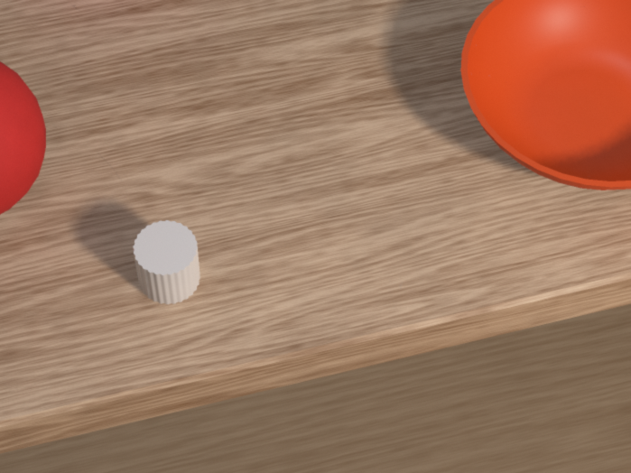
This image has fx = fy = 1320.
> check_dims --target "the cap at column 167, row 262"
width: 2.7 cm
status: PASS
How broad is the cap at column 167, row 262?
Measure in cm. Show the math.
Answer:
True span = 2.7 cm (your figure)
Answer: 2.7 cm
